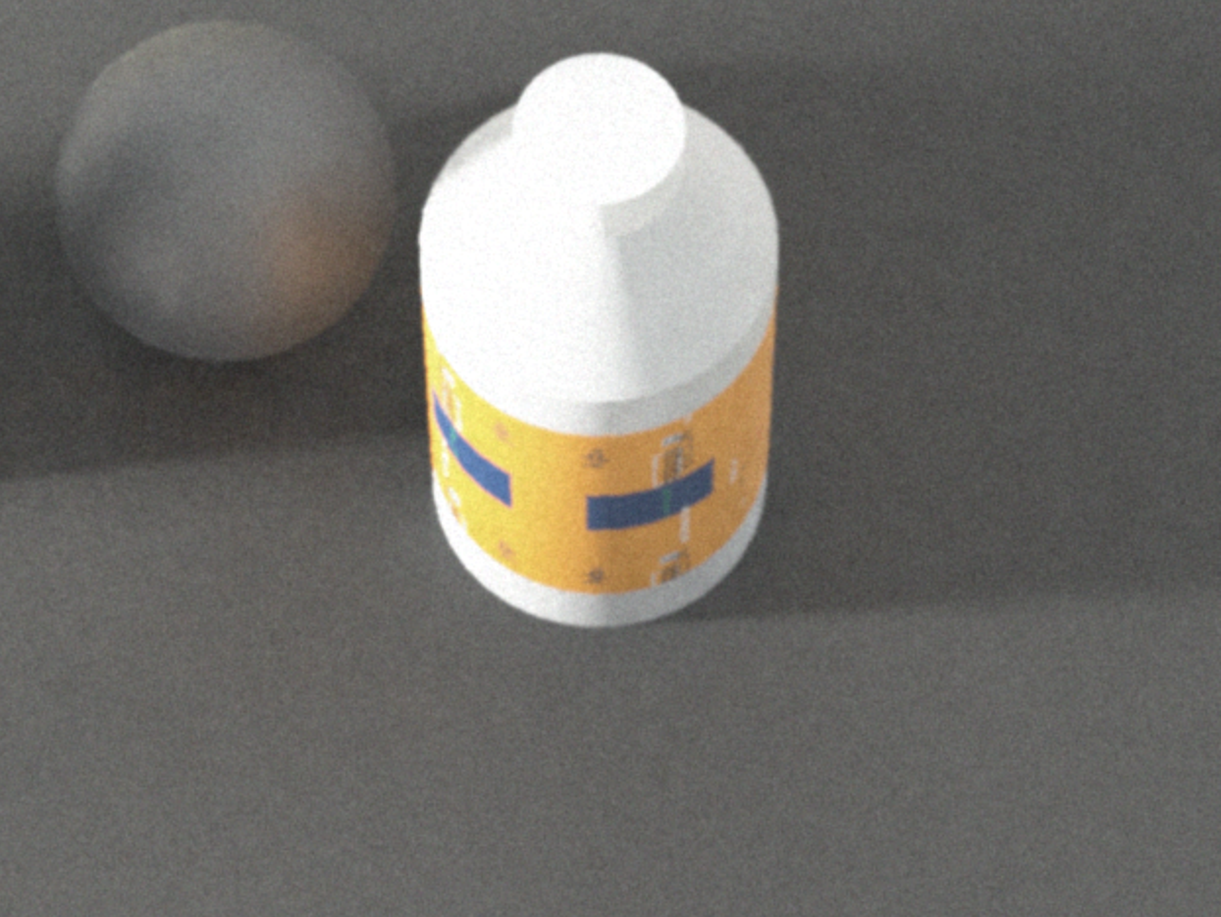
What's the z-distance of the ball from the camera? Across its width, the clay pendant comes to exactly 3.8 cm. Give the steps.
True span ≈ 6.5 cm
Endpoints: (55, 190), (393, 190)
Apparent span = 393 - 55 = 338 px
Focal length ≈ 6180 px
Distance from the camera = focal length × true span / apparent span = 6180 × 6.5 / 338 = 118.8 cm
